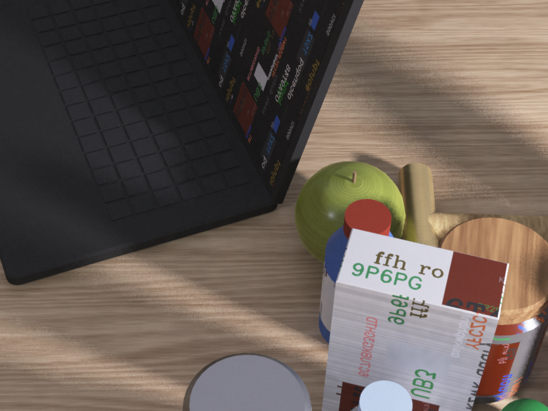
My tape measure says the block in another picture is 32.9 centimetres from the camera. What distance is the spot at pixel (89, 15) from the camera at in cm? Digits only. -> 101.7
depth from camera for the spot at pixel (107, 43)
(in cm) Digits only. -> 99.4
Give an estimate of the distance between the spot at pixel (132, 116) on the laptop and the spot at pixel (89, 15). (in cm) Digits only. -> 13.3
